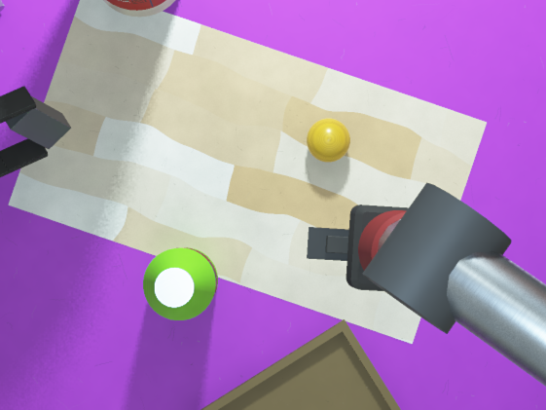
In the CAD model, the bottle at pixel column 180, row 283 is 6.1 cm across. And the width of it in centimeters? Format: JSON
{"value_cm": 6.1}
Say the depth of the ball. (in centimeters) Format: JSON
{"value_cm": 137.3}
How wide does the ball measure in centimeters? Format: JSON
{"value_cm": 3.8}
